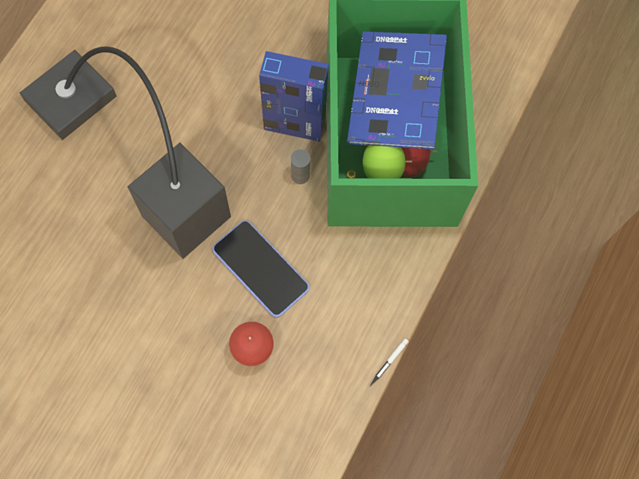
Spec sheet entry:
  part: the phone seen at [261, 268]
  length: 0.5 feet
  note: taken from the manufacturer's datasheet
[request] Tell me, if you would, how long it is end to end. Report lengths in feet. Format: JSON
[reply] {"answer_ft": 0.5}
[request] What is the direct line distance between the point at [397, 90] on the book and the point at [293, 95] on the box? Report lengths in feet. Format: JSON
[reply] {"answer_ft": 0.5}
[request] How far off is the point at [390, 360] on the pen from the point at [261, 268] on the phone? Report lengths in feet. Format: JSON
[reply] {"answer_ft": 0.8}
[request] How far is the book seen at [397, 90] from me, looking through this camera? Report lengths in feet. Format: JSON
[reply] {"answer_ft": 4.4}
